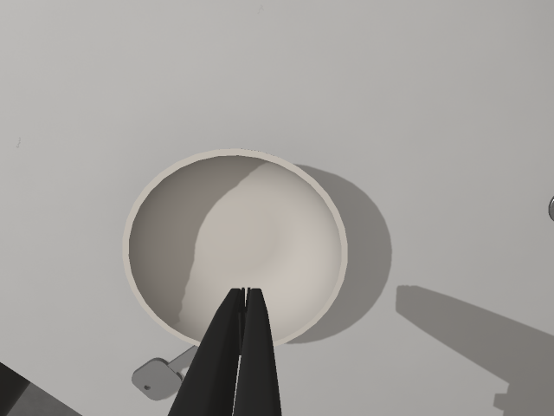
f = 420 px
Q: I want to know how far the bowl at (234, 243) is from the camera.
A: ~22.7 centimetres
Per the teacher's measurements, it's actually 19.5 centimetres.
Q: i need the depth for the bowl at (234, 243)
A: 19.5 centimetres
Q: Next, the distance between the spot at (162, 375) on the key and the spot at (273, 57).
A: ~16.8 centimetres
